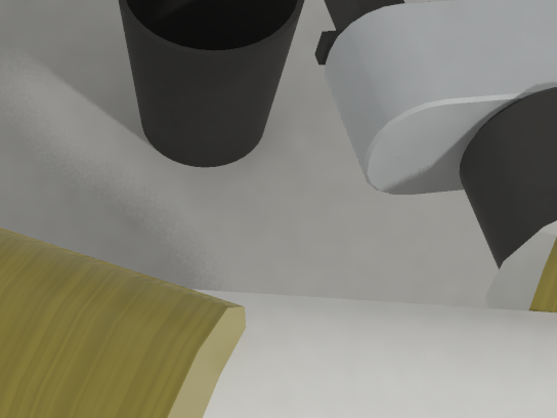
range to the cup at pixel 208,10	107.2 cm.
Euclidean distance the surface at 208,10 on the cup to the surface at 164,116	6.4 cm.
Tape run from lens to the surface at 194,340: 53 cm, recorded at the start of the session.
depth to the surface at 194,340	53 cm.
